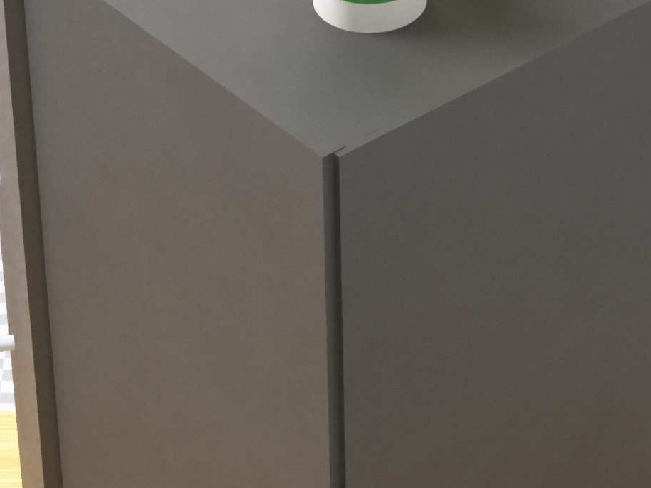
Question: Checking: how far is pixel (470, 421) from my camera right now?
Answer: ~1.75 m.

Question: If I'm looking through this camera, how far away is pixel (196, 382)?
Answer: ~1.77 m.

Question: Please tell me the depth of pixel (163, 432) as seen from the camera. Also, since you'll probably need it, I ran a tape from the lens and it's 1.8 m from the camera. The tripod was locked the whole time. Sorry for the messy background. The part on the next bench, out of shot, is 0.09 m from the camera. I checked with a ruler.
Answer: 1.8 m.

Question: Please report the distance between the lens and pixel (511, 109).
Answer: ~1.64 m.

